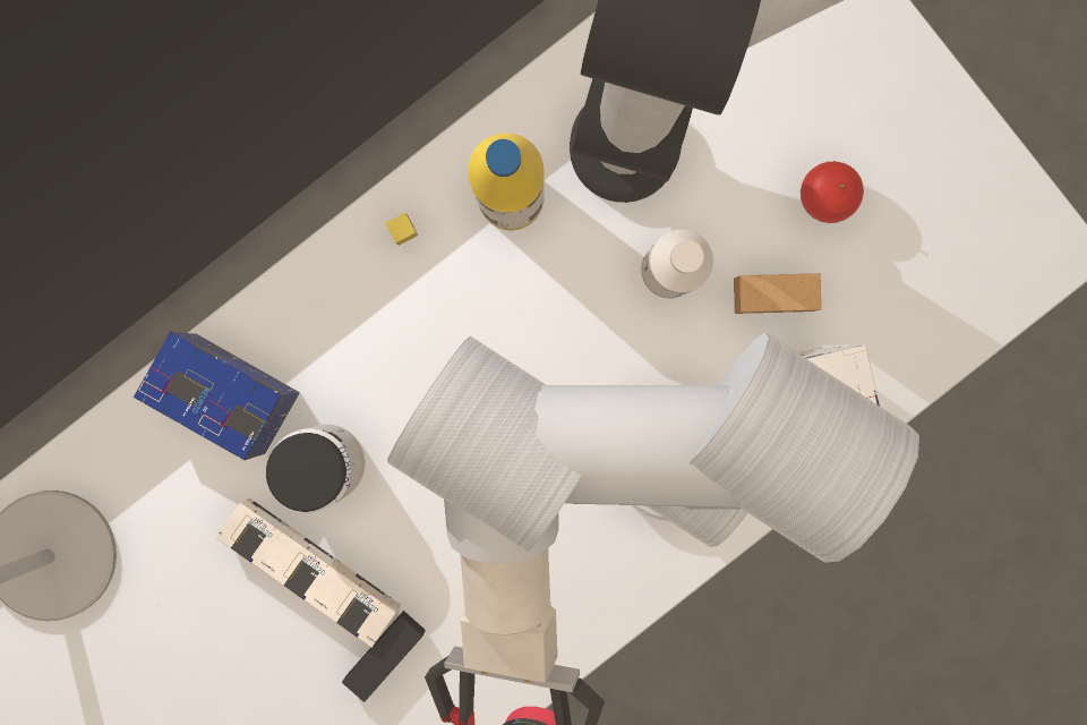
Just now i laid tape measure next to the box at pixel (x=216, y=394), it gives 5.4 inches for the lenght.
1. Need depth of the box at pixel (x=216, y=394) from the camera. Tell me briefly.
The depth of the box at pixel (x=216, y=394) is 39.1 inches.
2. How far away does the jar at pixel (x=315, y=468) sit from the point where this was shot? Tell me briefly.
The z-distance from the camera to the jar at pixel (x=315, y=468) is 38.1 inches.
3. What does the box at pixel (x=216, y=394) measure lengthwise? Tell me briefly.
The overall length of the box at pixel (x=216, y=394) works out to 5.4 inches.
